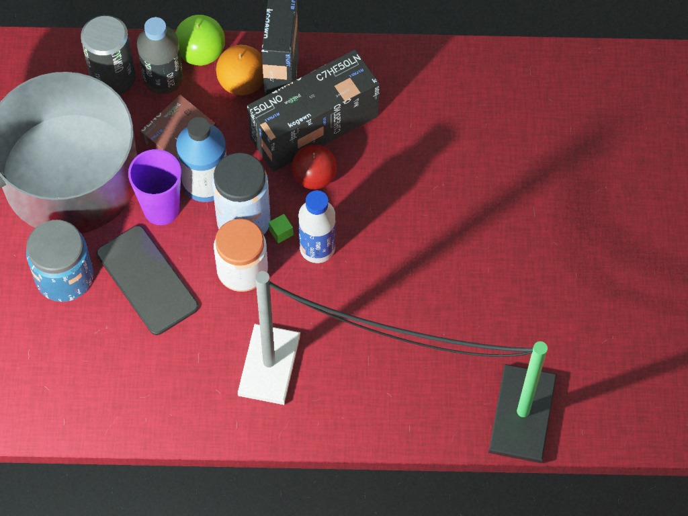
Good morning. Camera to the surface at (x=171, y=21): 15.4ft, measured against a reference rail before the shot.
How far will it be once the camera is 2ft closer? 13.4ft
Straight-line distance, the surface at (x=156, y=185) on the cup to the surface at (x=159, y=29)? 0.9ft
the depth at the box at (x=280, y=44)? 10.3ft
